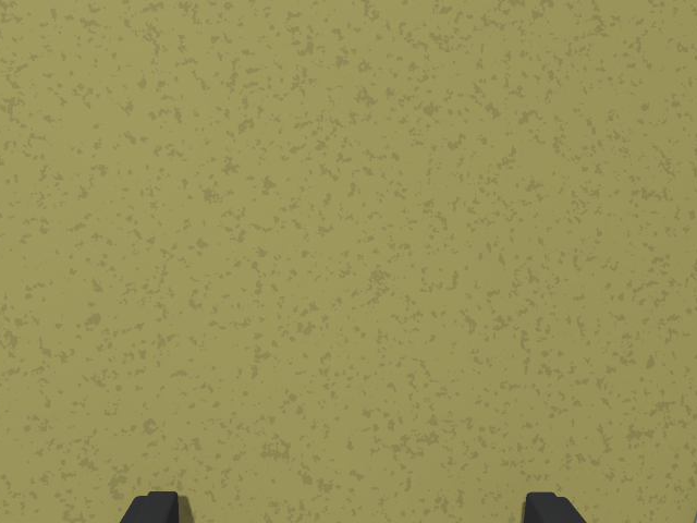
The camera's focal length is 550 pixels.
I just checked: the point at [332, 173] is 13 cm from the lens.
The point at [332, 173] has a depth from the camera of 13 cm.
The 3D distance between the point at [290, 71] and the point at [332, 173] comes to 3 cm.
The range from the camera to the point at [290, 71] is 13 cm.
